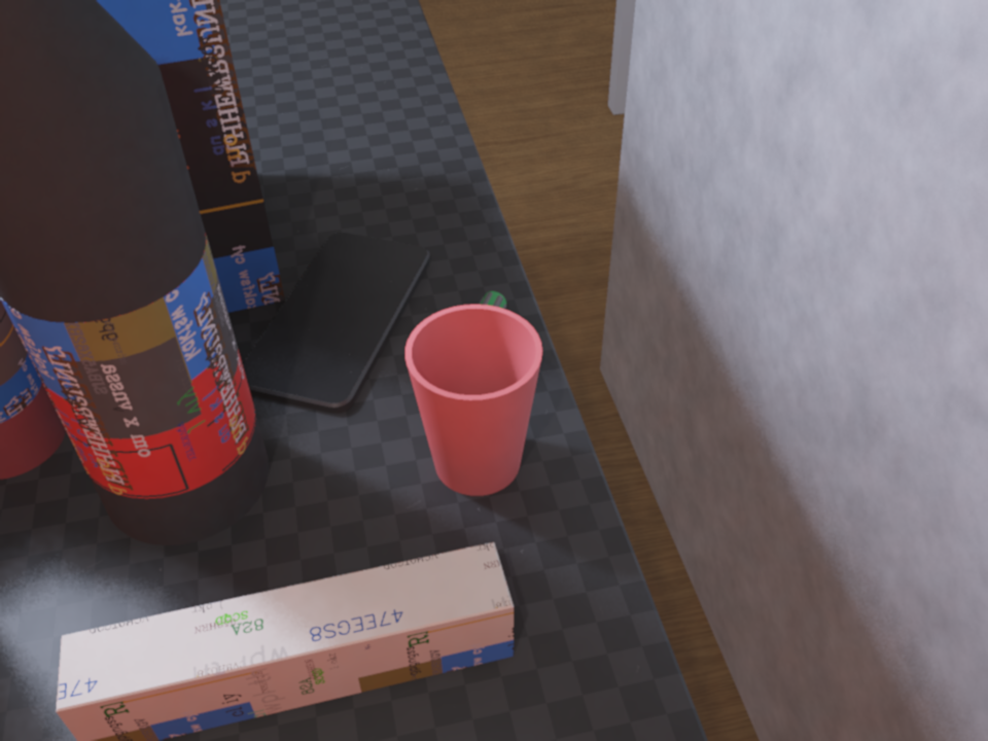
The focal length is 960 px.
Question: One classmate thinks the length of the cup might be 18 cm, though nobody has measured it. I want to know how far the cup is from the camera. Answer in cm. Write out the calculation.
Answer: True span ≈ 9.9 cm
Opposite edges: (447, 485), (483, 304)
Span in the image = √((483 − 447)² + (485 − 304)²) = 185 px
Depth = focal length × true span ÷ span in the image = 960 × 9.9 ÷ 185 = 51.4 cm
